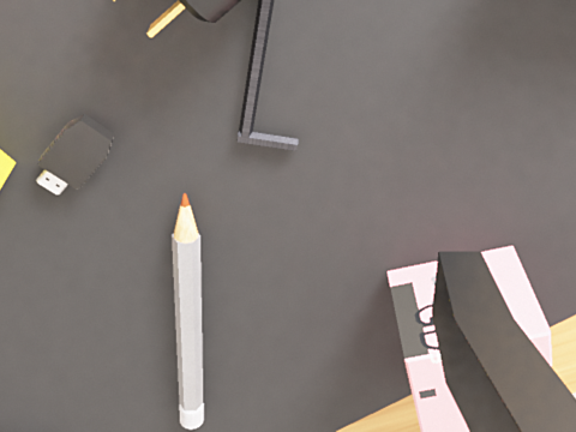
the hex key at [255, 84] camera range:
20.8 cm.
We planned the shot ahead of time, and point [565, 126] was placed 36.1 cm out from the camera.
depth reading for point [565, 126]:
36.1 cm.
